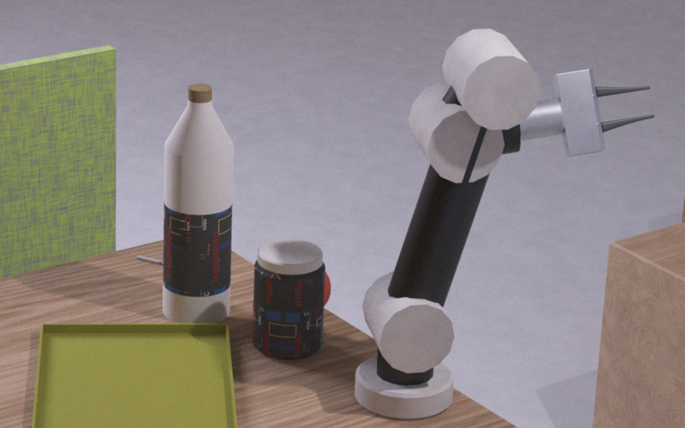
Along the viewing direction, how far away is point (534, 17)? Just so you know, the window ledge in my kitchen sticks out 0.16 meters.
Roughly 6.48 meters.

